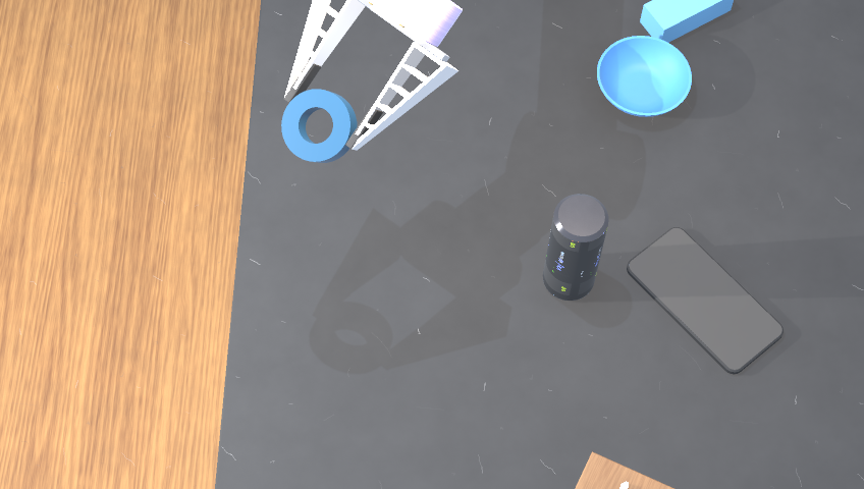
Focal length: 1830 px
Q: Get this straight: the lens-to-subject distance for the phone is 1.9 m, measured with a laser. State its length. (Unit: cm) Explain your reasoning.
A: Depth ≈ 190.0 cm (your figure)
Opposite edges: (650, 244), (760, 354)
Size in pixels = √((760 - 650)² + (354 - 244)²) = 156 px
Physical size = depth · size in pixels / focal length = 190.0 · 156 / 1830 = 16.2 cm
